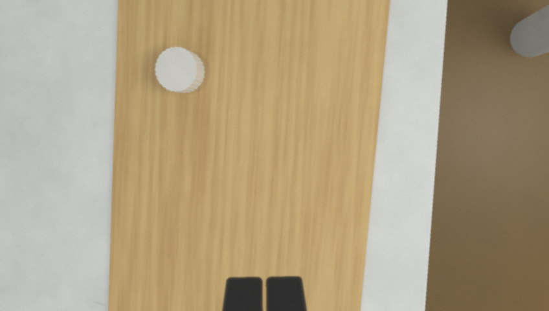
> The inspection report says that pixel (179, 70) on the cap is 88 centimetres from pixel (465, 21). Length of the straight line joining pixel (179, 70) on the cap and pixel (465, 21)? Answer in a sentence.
I'll go with the given 88 centimetres.
